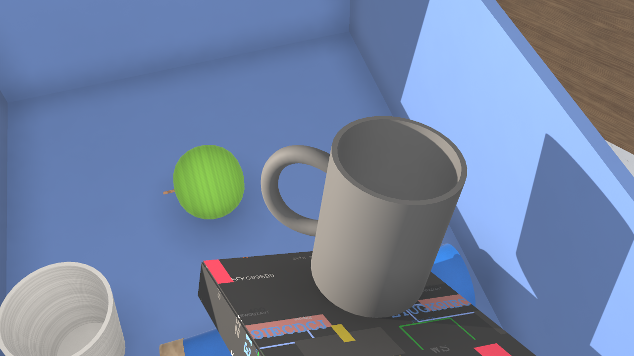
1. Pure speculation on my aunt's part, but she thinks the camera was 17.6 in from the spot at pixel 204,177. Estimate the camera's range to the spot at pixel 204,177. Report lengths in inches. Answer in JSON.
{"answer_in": 19.8}
